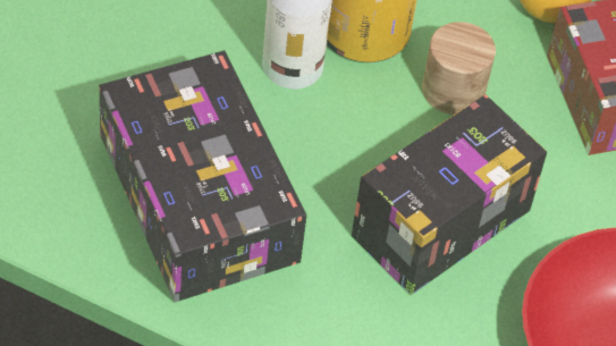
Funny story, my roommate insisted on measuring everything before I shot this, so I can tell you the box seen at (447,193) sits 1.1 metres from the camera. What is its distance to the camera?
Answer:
The answer is 1.1 metres.
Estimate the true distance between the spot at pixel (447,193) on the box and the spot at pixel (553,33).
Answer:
0.2 metres
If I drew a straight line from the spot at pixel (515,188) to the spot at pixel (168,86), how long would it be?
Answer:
Straight line: 0.2 metres.
